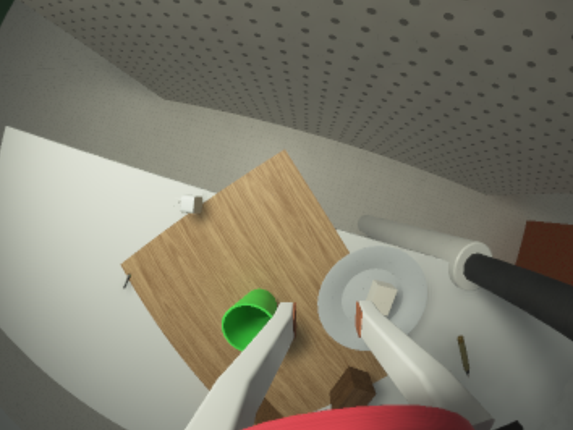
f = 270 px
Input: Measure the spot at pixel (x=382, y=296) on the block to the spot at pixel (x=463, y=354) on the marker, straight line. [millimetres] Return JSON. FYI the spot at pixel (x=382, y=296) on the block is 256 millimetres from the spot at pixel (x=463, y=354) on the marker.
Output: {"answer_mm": 256}
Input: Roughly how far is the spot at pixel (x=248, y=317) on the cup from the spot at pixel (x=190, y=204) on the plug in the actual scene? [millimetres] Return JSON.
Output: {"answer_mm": 208}
